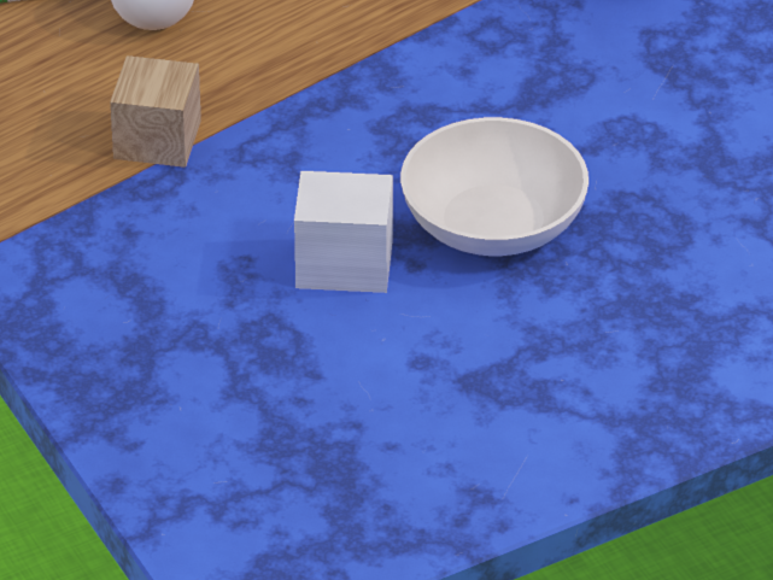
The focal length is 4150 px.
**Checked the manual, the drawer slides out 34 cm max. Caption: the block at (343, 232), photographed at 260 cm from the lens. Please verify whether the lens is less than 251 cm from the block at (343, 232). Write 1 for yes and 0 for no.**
0

